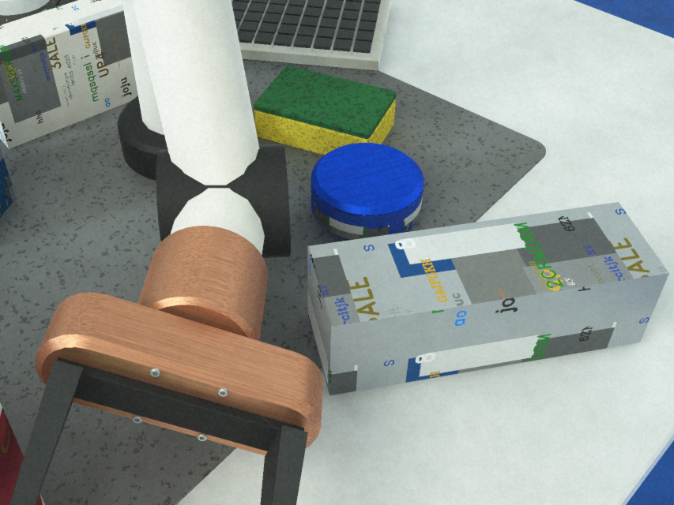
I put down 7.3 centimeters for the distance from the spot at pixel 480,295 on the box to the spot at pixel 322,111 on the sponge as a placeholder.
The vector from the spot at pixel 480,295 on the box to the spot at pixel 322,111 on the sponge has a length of 25.5 centimeters.
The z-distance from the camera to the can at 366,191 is 61.8 centimeters.
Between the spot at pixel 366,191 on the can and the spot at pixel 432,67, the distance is 24.4 centimeters.
